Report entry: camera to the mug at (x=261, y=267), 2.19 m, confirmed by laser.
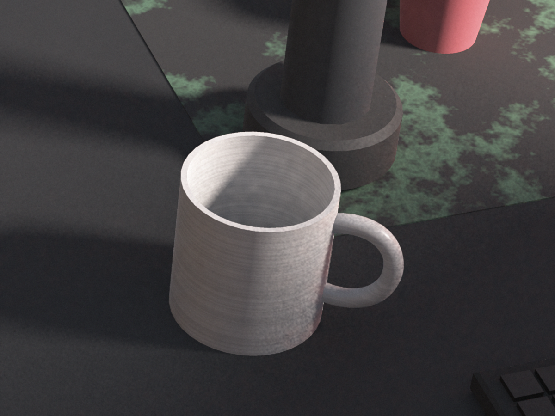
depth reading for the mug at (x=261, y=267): 2.19 m
